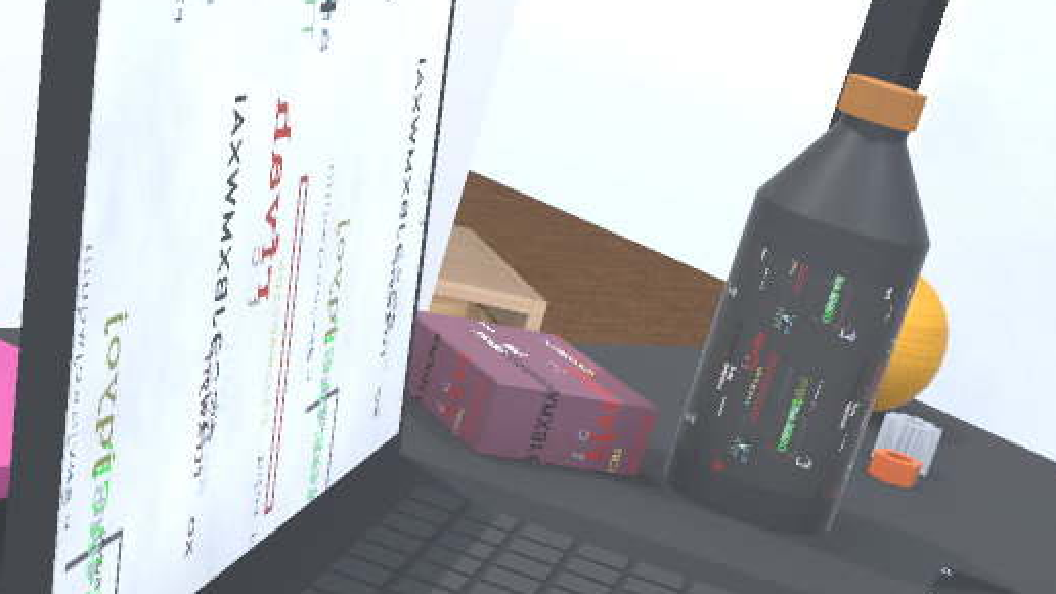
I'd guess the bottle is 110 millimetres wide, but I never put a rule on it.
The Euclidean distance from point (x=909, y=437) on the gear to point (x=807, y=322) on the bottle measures 195 millimetres.
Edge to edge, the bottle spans 66 millimetres.
